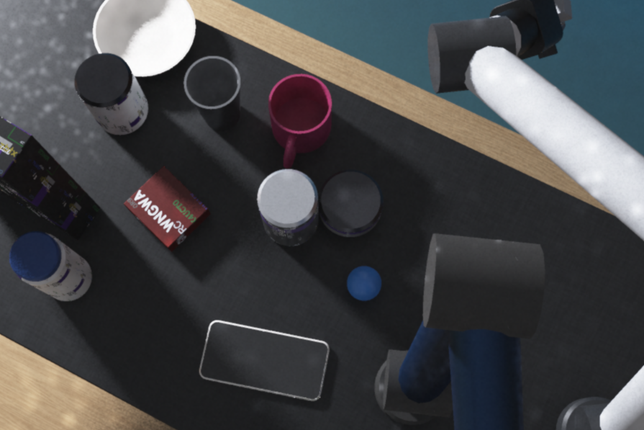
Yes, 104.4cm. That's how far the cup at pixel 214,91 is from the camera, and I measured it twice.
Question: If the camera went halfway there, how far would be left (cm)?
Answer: 52.2 centimetres

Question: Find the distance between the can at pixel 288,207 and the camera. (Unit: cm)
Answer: 93.1 centimetres

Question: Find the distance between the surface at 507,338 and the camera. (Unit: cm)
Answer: 55.3 centimetres

